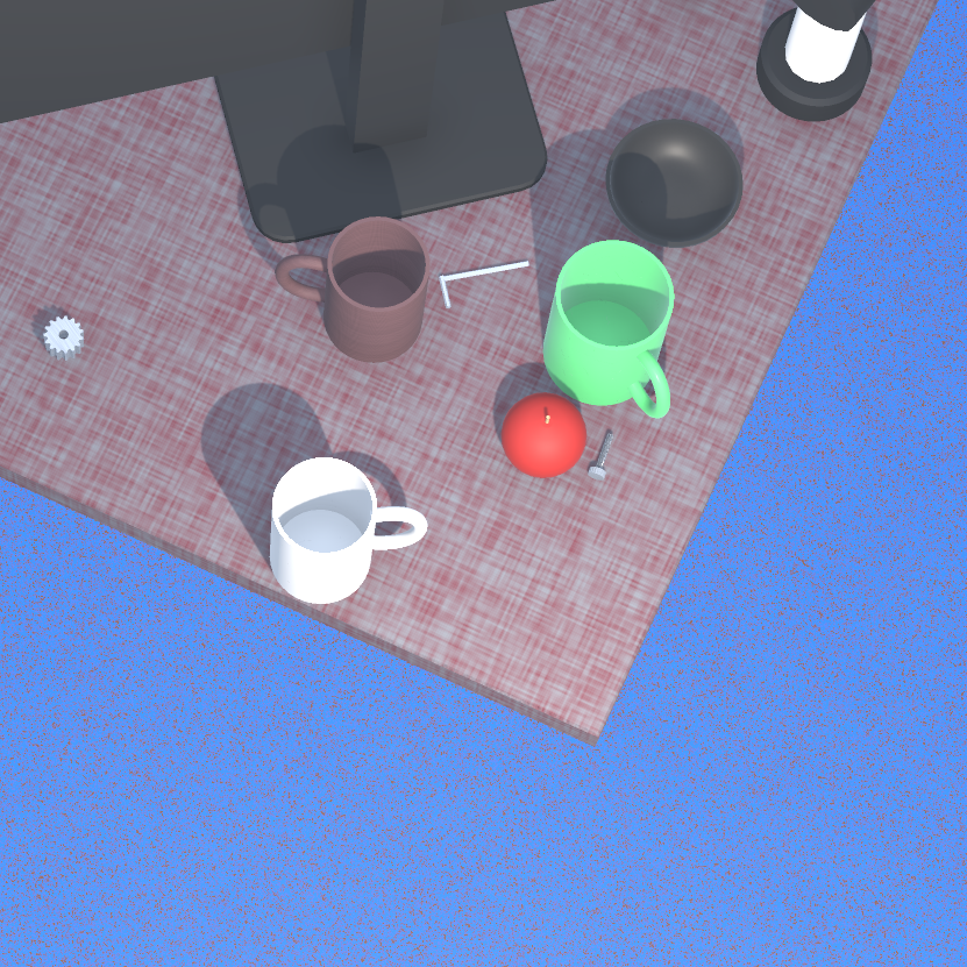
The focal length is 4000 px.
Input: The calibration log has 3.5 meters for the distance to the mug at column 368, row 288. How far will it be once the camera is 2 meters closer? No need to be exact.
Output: 1.5 meters
